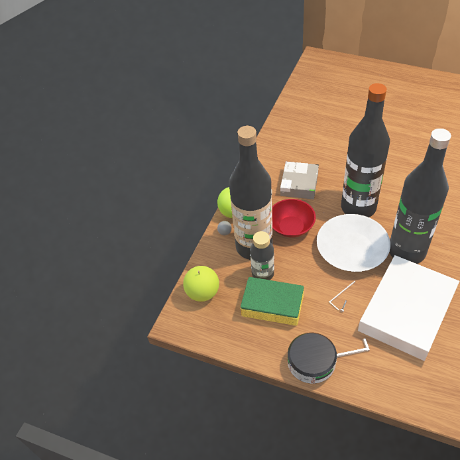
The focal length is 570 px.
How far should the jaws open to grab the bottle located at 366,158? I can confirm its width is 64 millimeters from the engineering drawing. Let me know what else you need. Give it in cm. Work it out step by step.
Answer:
Actual size: about 6.4 cm (from the question)
Answer: 6.4 cm
